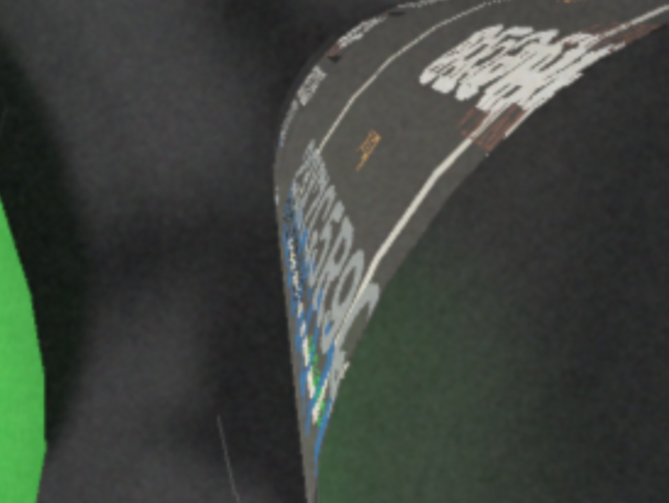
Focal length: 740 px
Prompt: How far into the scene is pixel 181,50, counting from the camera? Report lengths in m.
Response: 0.111 m

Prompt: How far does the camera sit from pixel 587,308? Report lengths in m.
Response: 0.018 m

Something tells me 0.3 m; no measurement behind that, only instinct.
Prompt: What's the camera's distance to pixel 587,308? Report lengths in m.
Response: 0.018 m

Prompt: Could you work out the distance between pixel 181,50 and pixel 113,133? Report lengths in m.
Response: 0.017 m

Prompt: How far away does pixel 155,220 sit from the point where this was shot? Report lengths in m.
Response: 0.119 m

